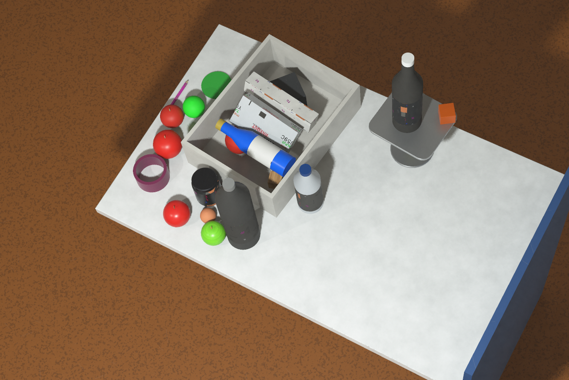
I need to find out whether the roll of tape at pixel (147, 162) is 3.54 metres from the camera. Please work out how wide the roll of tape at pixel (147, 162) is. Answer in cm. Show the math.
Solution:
Distance from the camera ≈ 309.7 cm
Edge pixels: (136, 180), (167, 166)
Size in the image = √((167 - 136)² + (180 - 166)²) = 34 px
Focal length ≈ 1150 px
Real size = distance from the camera · size in the image / focal length = 309.7 · 34 / 1150 = 9.2 cm
